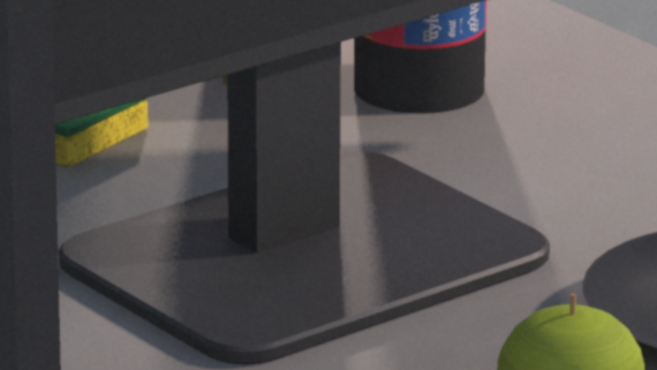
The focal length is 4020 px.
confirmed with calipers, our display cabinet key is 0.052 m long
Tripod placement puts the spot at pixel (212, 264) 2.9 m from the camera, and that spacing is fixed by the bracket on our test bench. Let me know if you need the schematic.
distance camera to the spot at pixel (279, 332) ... 2.8 m
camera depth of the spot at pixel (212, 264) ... 2.9 m
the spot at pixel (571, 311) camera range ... 2.65 m
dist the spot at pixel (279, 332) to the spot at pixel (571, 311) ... 0.25 m
